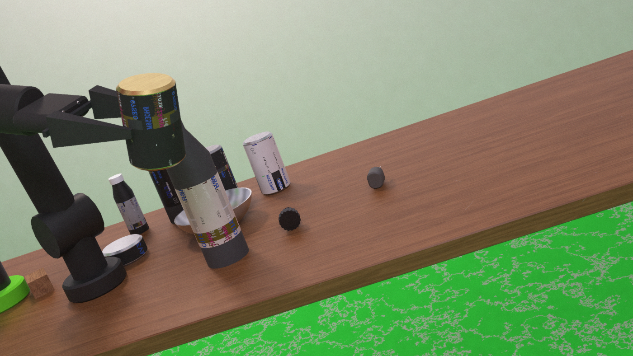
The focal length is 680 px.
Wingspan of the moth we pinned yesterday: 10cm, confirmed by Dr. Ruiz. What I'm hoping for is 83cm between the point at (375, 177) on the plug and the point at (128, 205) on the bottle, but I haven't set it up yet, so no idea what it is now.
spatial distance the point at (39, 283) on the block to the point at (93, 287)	18cm
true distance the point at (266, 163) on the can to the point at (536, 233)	143cm
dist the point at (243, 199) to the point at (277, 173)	9cm
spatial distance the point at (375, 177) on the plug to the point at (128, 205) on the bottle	56cm
